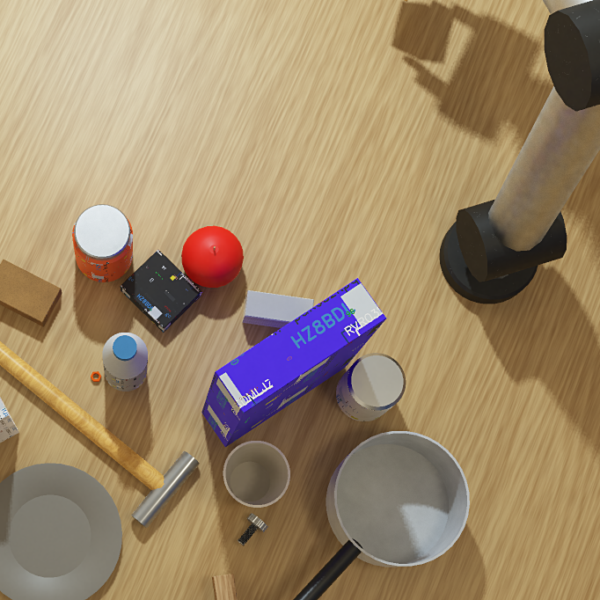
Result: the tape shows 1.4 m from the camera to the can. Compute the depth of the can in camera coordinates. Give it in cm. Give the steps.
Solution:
Distance from the camera = 140.0 cm (your figure)
Answer: 140.0 cm
